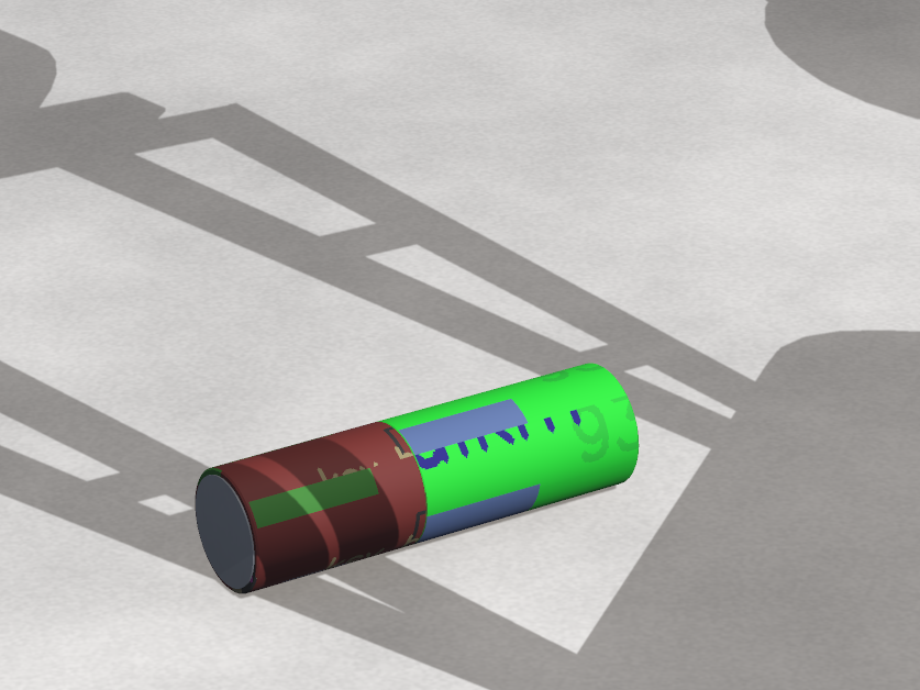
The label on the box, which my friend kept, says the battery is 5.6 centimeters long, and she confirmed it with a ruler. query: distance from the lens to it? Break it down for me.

True size = 5.6 cm (your figure)
Edges: (200, 538), (633, 414)
Size in the image = sqrt((633 - 200)^2 + (538 - 414)^2) = 450 px
Focal length ≈ 3880 px
Depth = focal length * true size / size in the image = 3880 * 5.6 / 450 = 48.3 cm
